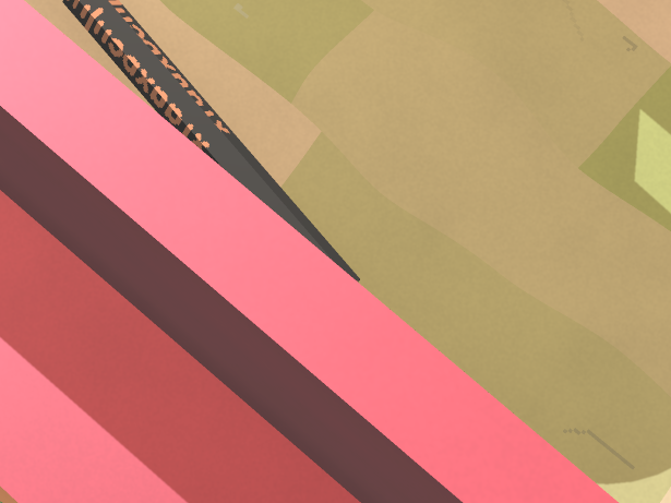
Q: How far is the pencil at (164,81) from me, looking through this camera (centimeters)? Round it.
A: That's 32cm.
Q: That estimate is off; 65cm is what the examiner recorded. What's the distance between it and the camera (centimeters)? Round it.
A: 65cm from the camera.
